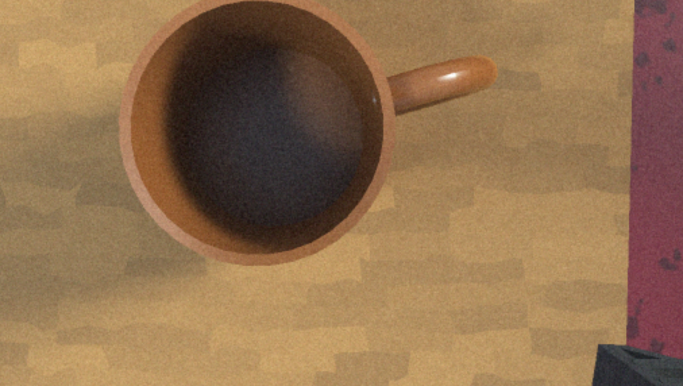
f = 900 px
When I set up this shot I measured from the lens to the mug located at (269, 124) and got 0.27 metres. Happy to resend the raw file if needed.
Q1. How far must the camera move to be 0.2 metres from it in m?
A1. 0.07 metres.

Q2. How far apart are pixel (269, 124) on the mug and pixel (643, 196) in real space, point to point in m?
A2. Around 0.115 metres.

